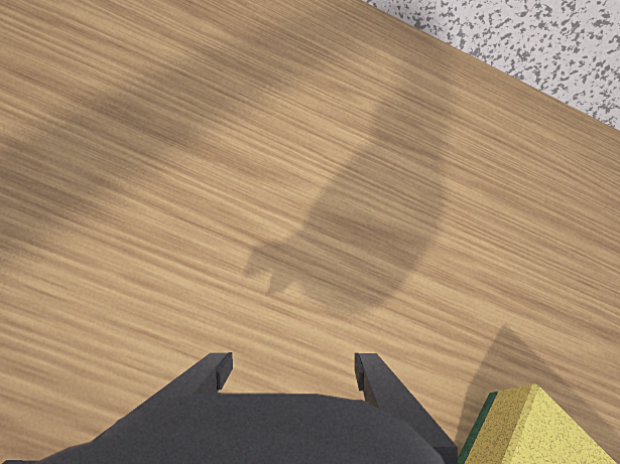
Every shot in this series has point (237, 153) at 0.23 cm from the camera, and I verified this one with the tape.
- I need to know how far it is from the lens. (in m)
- That 0.23 cm doesn't fit this picture. I'd estimate 0.234 m.
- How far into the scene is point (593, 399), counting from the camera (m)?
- 0.214 m
